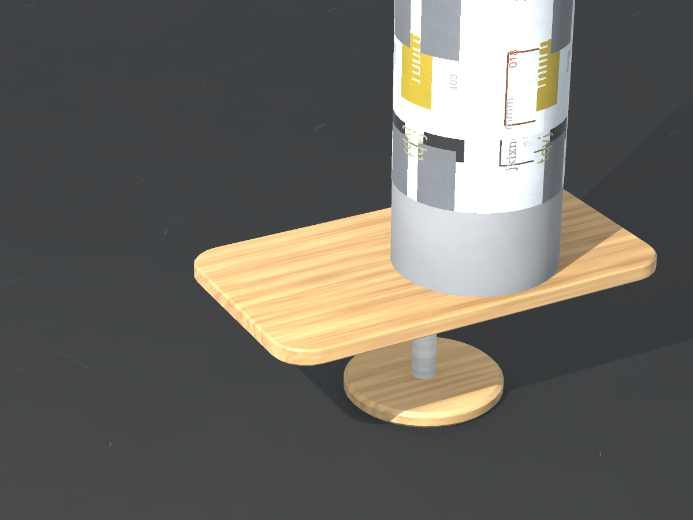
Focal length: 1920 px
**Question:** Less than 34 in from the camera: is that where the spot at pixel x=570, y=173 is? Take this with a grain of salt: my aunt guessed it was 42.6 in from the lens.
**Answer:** Nope

